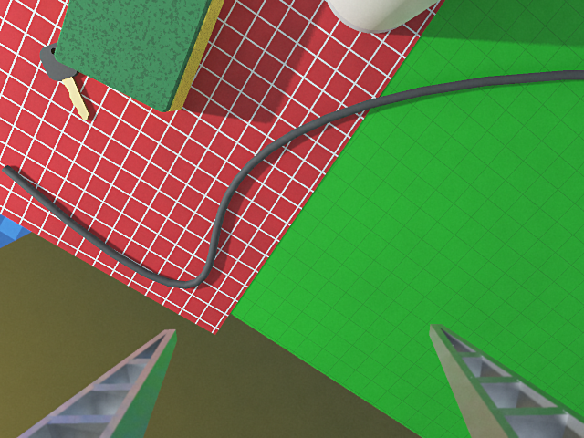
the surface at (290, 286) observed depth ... 317mm.
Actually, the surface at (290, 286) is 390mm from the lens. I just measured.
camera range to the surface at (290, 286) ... 390mm.
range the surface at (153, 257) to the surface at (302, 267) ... 140mm.
